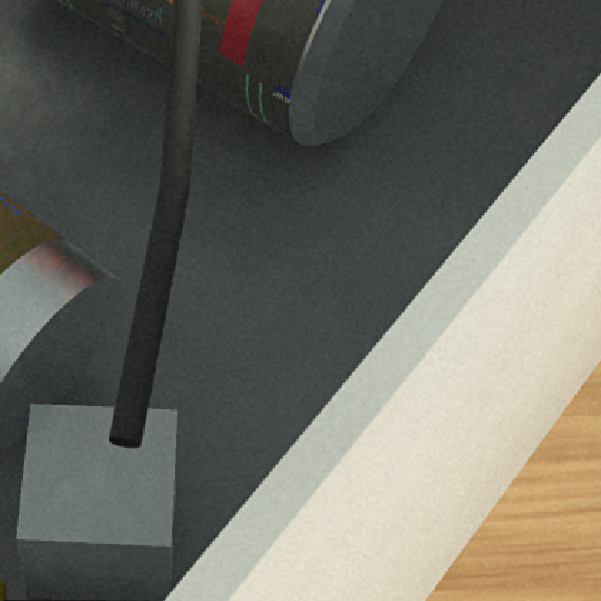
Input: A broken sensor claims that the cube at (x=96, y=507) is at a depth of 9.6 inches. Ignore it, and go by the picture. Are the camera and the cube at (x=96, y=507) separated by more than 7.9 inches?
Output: Yep.
